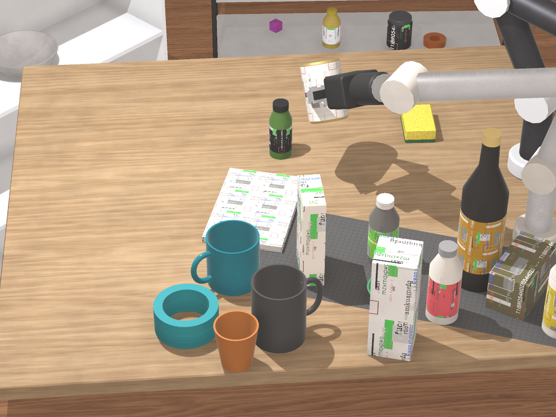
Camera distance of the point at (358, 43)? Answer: 4.25m
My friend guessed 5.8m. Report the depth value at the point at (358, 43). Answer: 4.25m
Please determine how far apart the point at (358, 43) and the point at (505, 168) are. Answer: 1.63m
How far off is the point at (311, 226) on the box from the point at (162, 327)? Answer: 0.29m
